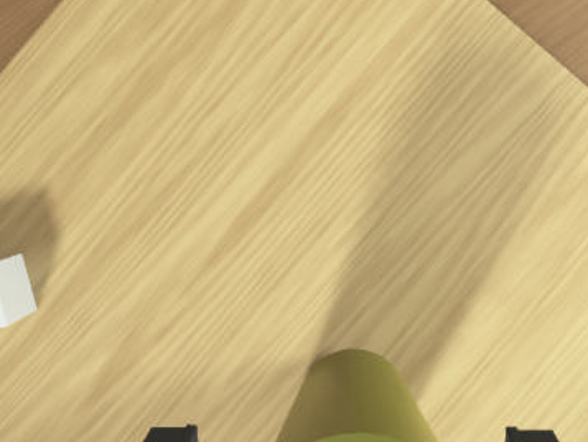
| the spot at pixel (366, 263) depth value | 30 centimetres |
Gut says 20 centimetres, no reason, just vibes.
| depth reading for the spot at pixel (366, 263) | 30 centimetres |
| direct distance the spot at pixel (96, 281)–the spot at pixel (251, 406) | 9 centimetres |
